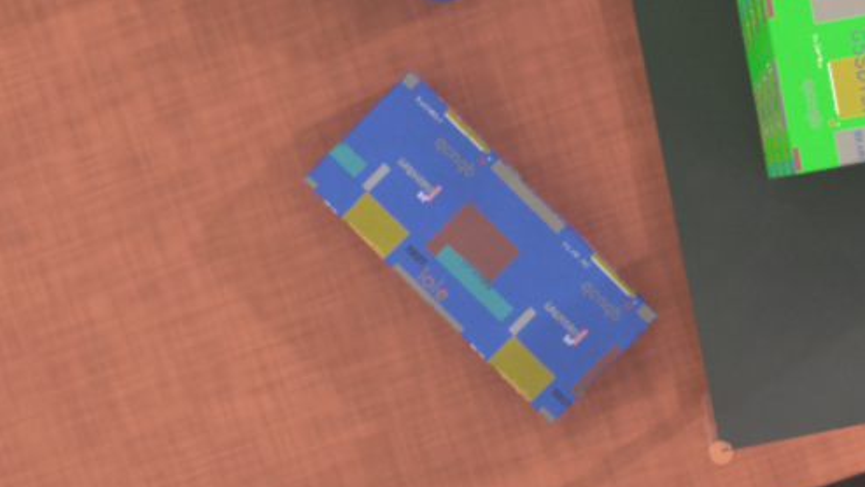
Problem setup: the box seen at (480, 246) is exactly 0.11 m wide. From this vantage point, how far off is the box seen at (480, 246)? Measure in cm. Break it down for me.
True span ≈ 11.0 cm (your figure)
Edges: (427, 300), (534, 192)
Span in pixels = √((534 - 427)² + (300 - 192)²) = 152 px
Focal length ≈ 2760 px
Depth = focal length · true span / span in pixels = 2760 · 11.0 / 152 = 199.7 cm
